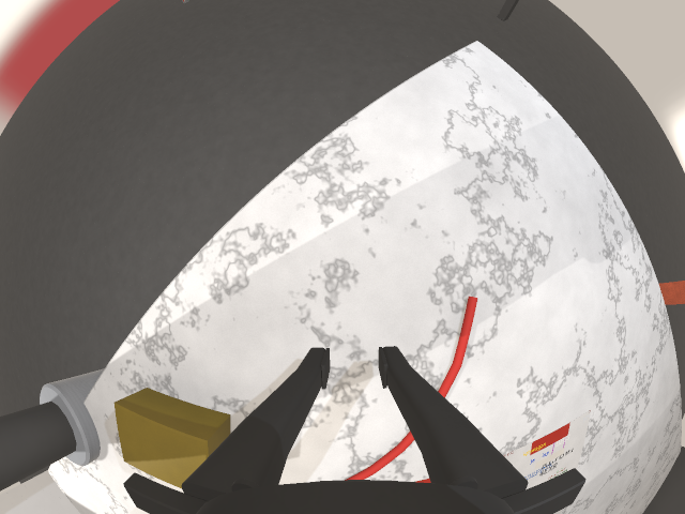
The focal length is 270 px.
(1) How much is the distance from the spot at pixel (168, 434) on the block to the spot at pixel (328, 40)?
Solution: ~171.5 centimeters
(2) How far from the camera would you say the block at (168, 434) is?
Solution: ~10.9 centimeters
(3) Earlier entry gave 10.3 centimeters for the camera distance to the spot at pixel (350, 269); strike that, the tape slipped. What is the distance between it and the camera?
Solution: ~16.8 centimeters
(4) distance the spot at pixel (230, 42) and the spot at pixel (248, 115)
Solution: ~69.2 centimeters
